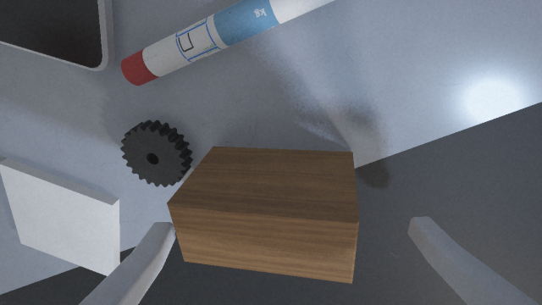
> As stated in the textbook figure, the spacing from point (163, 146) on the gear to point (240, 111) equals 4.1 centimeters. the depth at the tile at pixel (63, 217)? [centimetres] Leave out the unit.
17.8
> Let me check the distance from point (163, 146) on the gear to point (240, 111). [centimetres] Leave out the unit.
4.1
